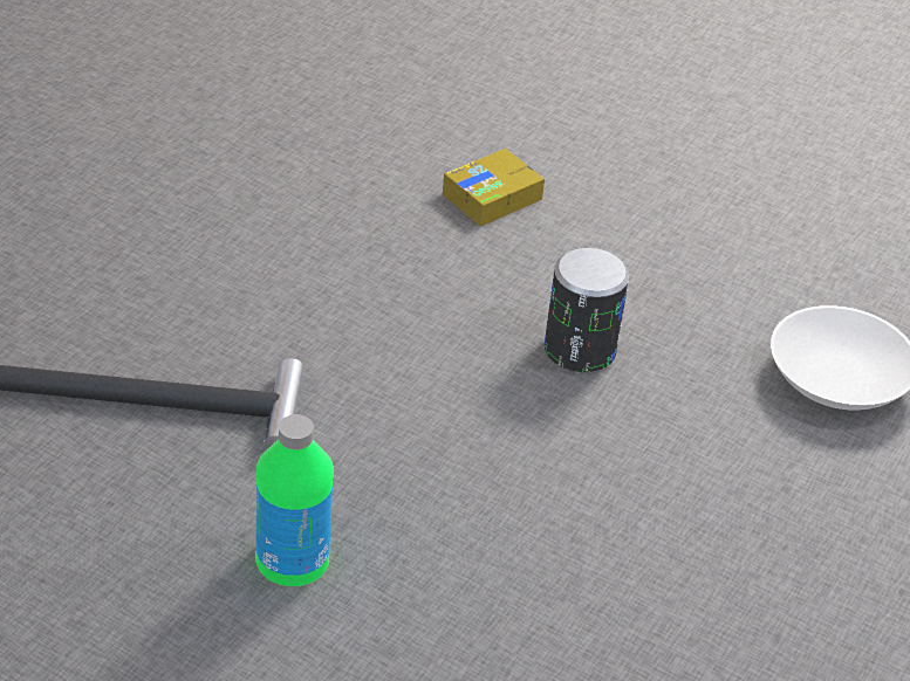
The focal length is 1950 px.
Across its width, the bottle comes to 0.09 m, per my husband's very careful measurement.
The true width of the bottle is 0.09 m.
